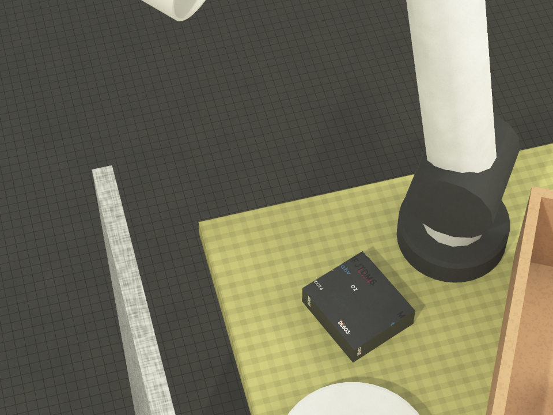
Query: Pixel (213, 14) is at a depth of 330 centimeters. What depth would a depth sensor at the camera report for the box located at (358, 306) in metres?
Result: 1.73 meters.
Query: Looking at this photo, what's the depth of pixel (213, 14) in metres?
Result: 3.3 meters.
